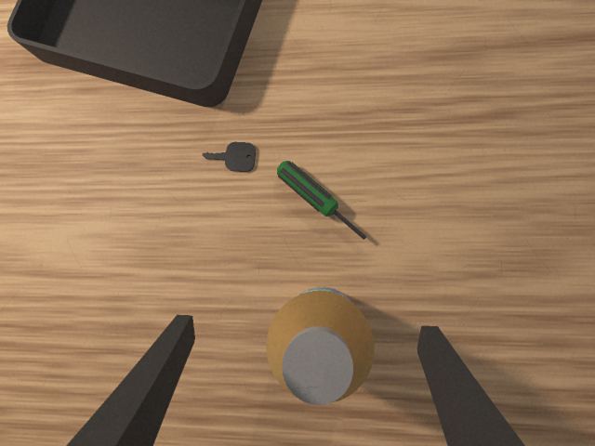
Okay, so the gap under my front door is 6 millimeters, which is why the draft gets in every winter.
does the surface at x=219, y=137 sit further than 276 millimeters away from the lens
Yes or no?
yes
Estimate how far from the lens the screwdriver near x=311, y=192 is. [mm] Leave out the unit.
299
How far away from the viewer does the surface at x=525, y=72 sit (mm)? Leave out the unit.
317
